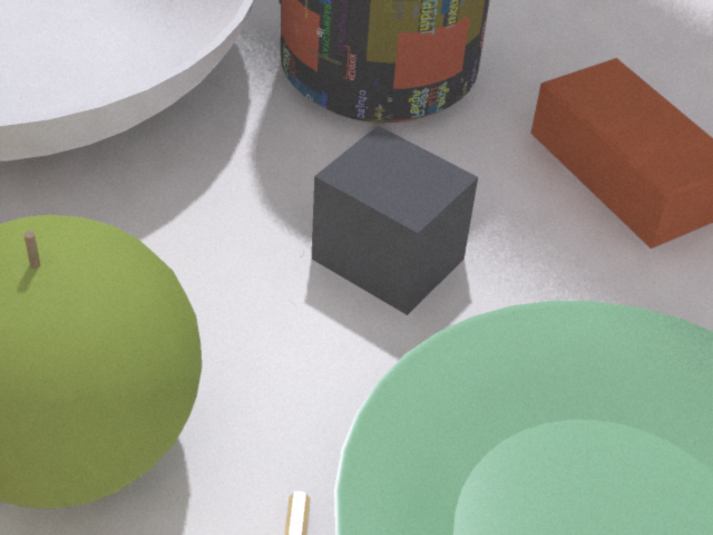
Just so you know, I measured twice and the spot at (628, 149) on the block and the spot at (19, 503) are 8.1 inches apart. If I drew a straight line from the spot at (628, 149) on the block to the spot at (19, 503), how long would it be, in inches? 8.1 inches
